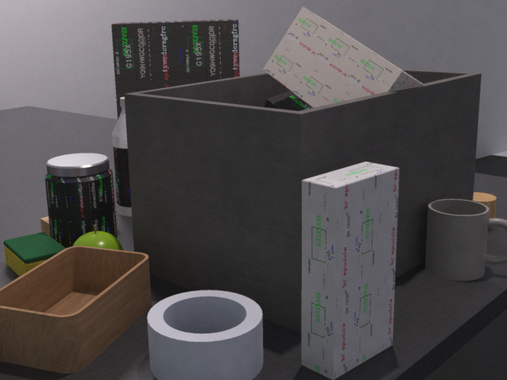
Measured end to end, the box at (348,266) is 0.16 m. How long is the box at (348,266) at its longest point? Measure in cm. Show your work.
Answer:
Actual size = 16.0 cm, as given
No estimate is needed, so the answer is 16.0 cm.
